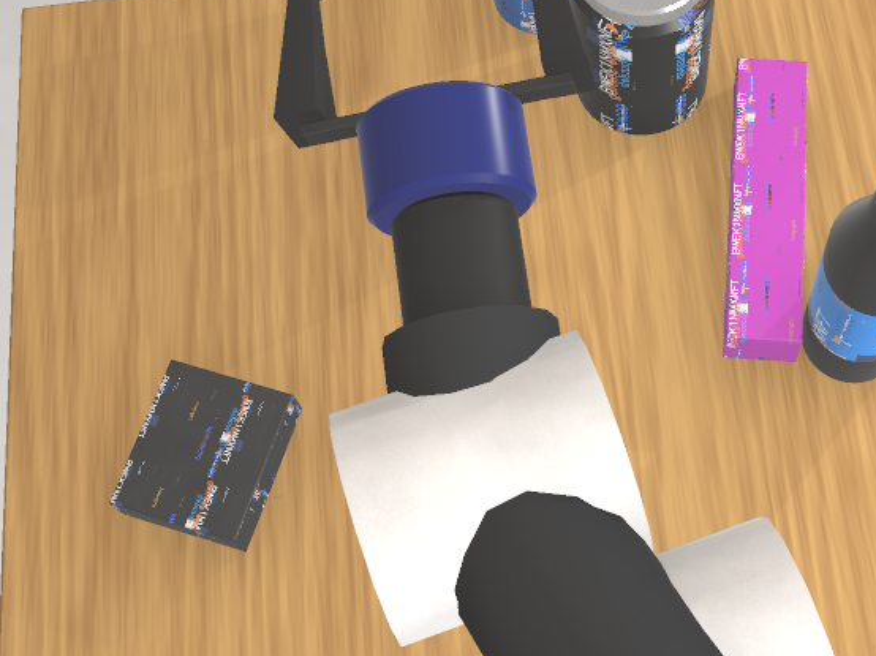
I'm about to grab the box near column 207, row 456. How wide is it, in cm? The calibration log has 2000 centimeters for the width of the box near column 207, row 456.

Roughly 8 centimeters. The 2000 centimeters figure must have the wrong number or unit.

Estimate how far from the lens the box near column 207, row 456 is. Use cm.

approx. 85 centimeters

